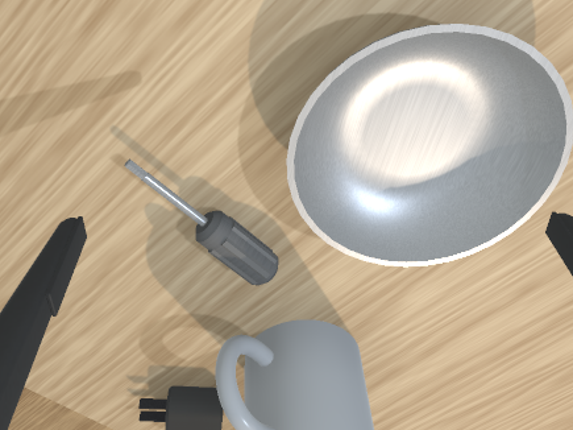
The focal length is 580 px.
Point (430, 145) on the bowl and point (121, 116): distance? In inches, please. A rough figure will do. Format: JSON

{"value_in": 5}

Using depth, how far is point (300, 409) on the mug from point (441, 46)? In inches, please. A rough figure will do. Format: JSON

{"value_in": 7}

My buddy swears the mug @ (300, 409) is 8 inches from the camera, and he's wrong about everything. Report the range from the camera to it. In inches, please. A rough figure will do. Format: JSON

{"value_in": 12}

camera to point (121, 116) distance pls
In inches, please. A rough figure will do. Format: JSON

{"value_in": 10}

